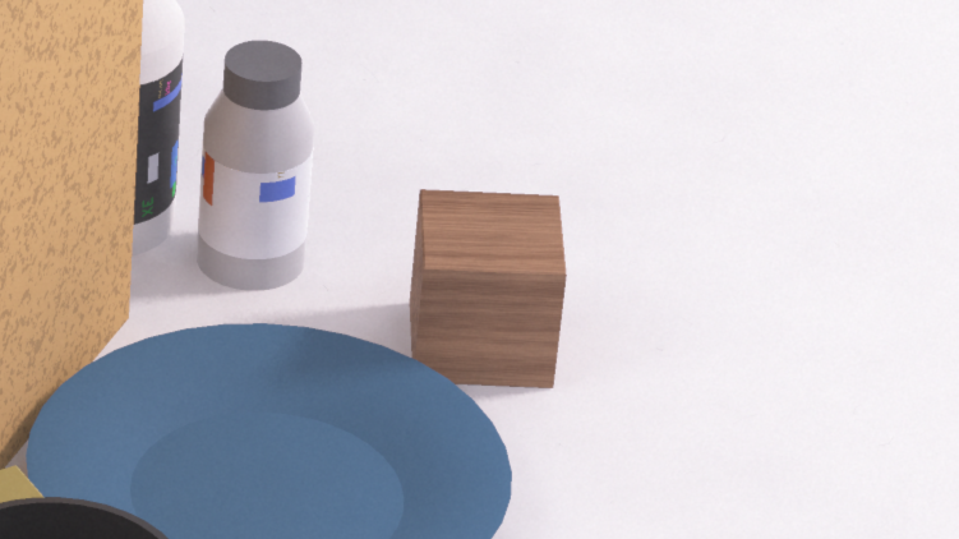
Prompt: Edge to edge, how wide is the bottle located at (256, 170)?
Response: 0.04m.

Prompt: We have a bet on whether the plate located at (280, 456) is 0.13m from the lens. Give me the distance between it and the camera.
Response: 1.66m.

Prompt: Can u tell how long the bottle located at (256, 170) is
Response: 0.1m.

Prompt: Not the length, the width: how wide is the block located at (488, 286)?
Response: 0.06m.

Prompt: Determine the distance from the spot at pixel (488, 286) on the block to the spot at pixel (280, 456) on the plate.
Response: 0.1m.

